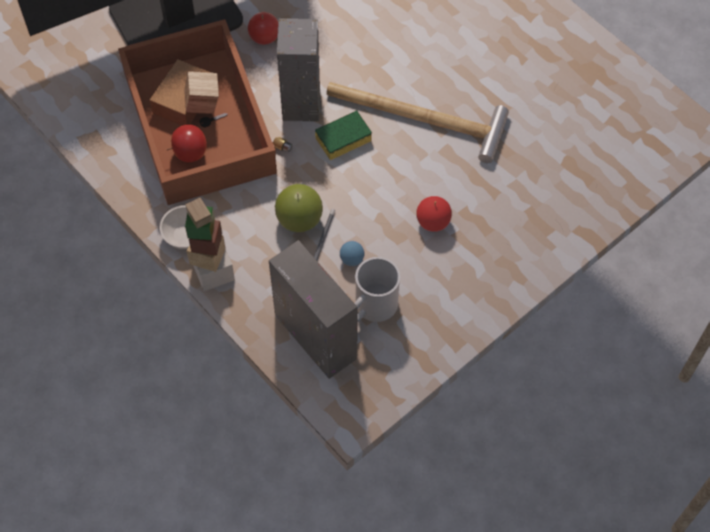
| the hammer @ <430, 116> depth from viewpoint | 7.4 feet |
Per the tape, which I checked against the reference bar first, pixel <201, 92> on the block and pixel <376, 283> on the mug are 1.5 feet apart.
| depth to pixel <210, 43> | 7.7 feet |
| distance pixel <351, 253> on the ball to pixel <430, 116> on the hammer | 1.1 feet |
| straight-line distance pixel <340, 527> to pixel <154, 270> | 2.7 feet |
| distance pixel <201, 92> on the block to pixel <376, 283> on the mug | 1.5 feet |
